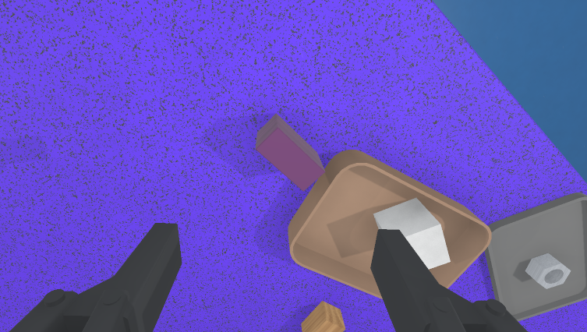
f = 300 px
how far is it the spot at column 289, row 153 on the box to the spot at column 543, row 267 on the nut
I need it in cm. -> 38.7 centimetres
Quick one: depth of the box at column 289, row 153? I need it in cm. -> 27.9 centimetres
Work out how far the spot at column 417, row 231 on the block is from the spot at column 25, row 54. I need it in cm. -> 43.3 centimetres
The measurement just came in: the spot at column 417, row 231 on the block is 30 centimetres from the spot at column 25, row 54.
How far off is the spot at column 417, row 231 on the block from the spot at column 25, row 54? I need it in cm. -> 30 centimetres
